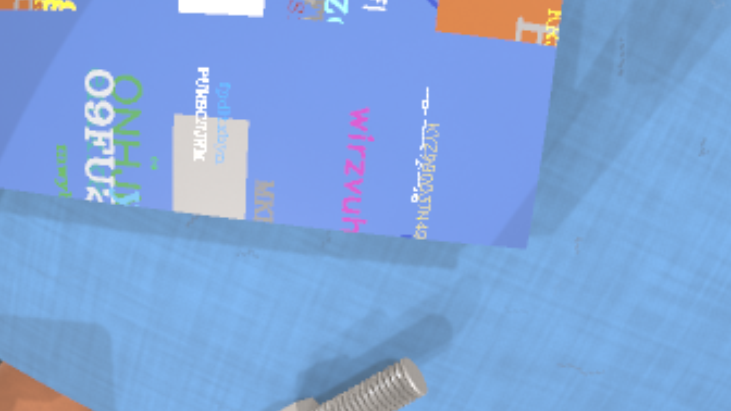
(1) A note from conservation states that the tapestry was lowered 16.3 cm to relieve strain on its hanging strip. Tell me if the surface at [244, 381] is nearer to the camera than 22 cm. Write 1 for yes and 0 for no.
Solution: 1
